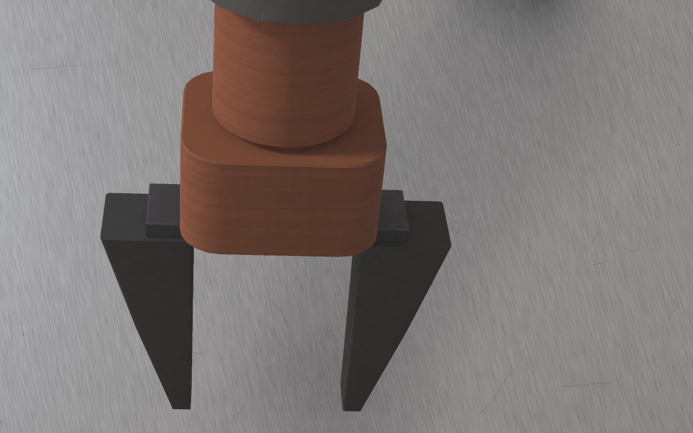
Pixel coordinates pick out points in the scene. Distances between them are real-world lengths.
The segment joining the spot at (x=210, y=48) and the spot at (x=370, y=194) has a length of 45.5 centimeters.
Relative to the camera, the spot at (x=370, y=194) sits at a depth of 43.5 centimeters.
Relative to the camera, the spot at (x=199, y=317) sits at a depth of 83 centimeters.
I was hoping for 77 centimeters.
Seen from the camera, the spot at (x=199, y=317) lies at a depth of 83 centimeters.
